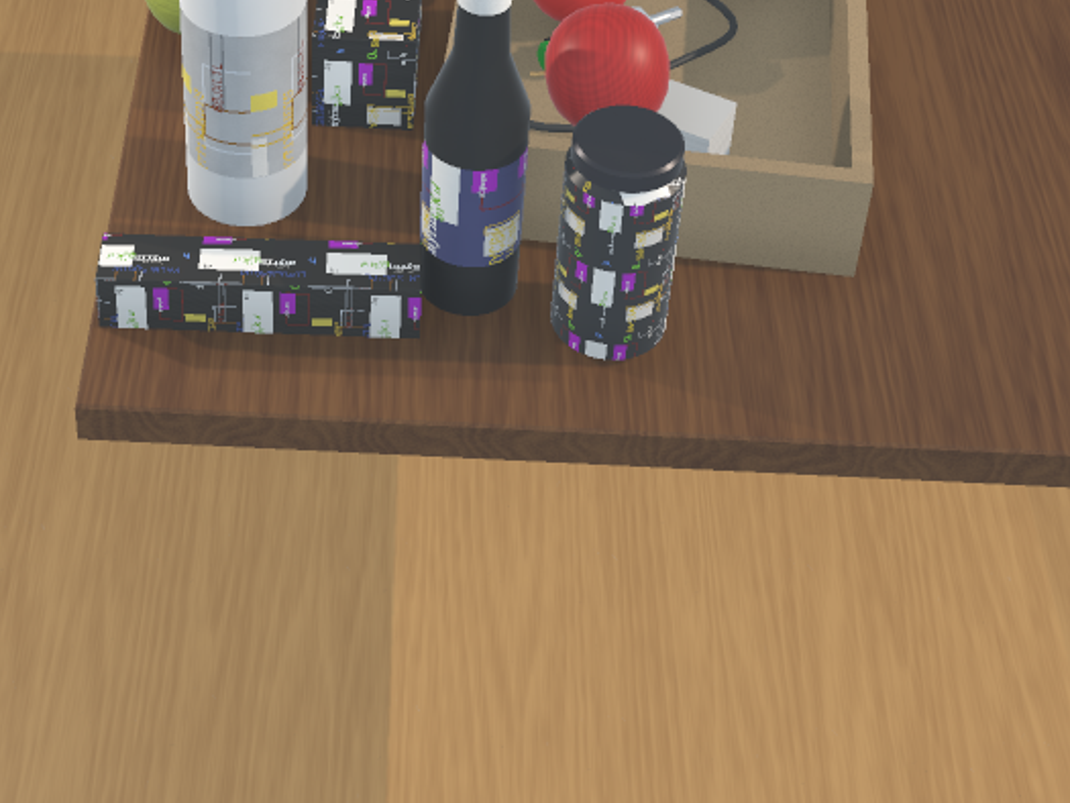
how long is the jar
Along its longest axis, the jar measures 15 cm.
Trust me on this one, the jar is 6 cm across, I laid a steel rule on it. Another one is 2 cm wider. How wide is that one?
Going by the figure you gave, it's 8 cm.
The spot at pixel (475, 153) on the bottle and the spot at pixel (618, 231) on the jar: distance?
As the crow flies, the spot at pixel (475, 153) on the bottle to the spot at pixel (618, 231) on the jar is 8 cm.
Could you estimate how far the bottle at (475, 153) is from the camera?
Along the camera's viewing axis, the bottle at (475, 153) is 118 cm out.
